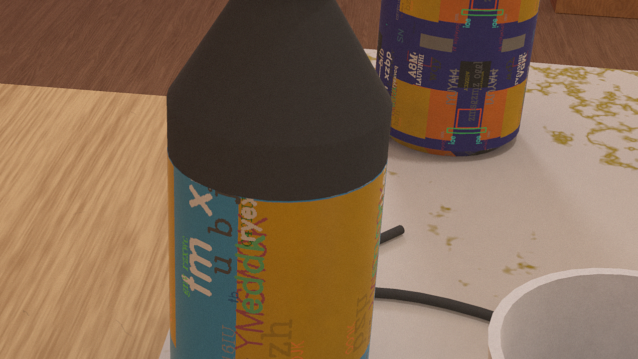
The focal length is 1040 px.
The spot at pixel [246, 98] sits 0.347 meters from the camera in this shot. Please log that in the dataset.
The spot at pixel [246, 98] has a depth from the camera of 0.347 meters.
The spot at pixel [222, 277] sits 0.374 meters from the camera.
